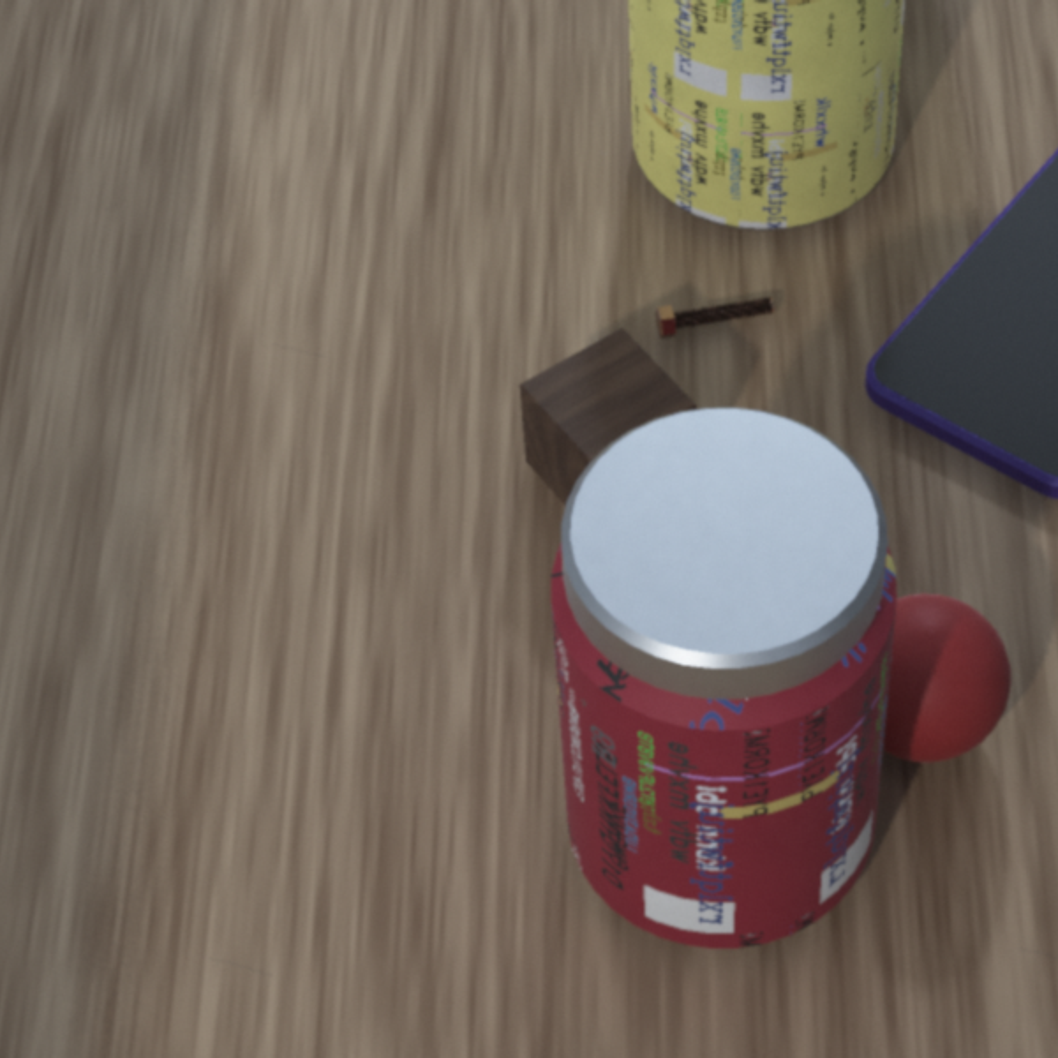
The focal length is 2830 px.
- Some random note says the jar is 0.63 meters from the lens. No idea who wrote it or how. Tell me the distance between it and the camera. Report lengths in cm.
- 55.8 cm
